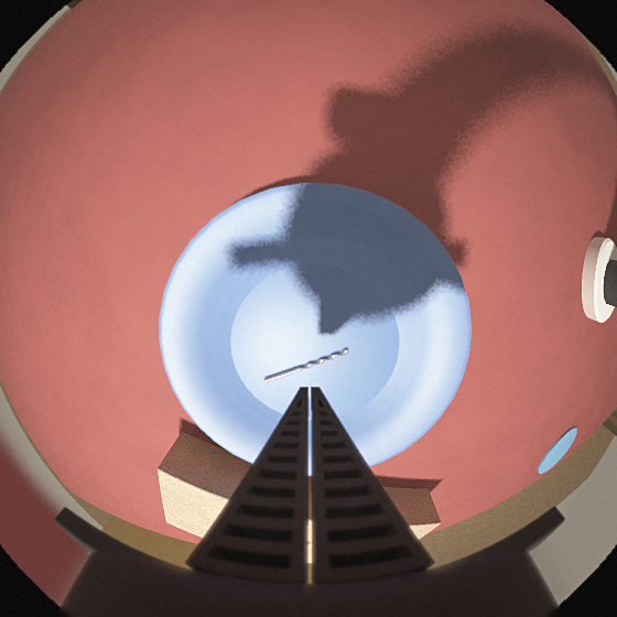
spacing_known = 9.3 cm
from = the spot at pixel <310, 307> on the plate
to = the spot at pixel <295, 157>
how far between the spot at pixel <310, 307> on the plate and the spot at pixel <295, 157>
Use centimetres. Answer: I get 9.3 cm.
